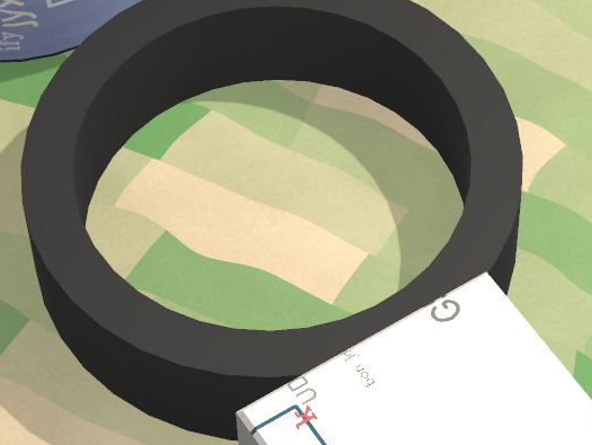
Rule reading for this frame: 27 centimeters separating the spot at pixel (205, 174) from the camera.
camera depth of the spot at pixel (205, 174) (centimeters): 27
